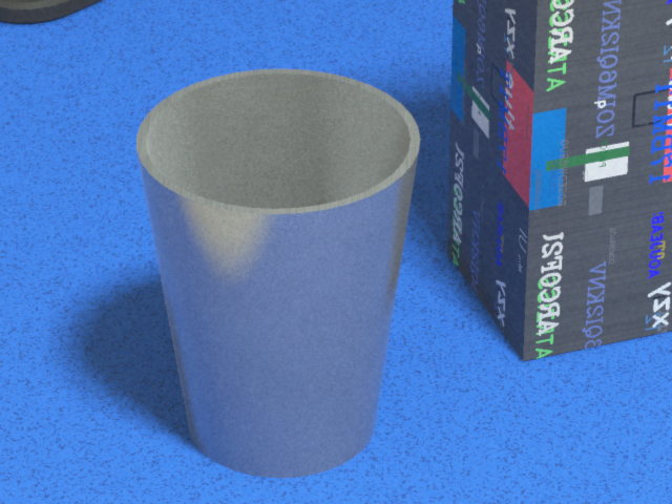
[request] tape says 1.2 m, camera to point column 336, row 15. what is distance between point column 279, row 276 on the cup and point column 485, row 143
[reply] Around 0.13 m
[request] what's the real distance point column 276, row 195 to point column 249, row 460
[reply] Around 0.088 m
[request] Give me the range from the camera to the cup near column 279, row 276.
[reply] Around 0.886 m
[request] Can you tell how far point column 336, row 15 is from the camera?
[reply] 1.2 m
